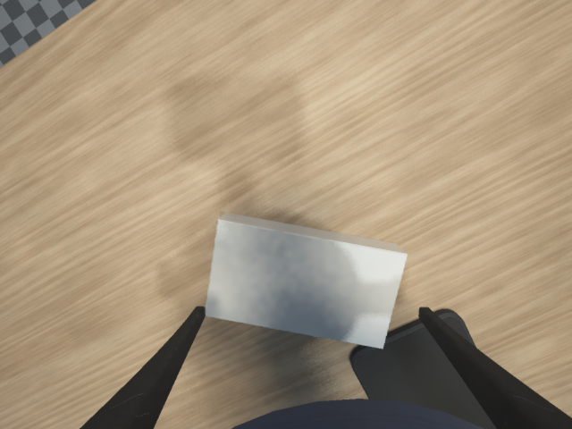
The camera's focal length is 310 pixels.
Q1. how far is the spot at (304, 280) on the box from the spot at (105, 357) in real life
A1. 14.3 centimetres.

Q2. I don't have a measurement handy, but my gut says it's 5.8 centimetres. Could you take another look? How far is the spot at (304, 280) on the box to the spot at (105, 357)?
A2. 14.3 centimetres.

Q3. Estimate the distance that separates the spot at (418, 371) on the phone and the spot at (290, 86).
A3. 18 centimetres.

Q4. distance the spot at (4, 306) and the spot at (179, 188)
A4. 13.9 centimetres.

